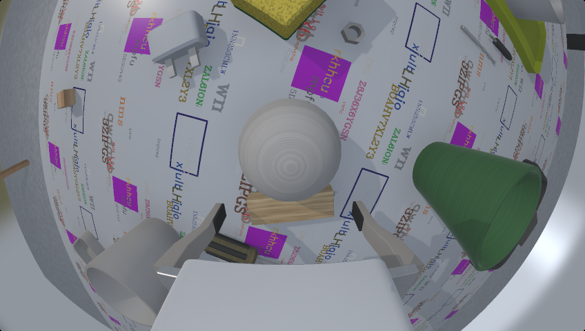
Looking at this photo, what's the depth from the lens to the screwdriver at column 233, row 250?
17.9 centimeters
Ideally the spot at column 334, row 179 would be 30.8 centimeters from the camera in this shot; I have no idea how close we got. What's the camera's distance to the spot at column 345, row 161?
17.4 centimeters
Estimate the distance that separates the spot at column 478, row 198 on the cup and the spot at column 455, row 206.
2.2 centimeters
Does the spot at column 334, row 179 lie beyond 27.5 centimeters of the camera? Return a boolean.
false
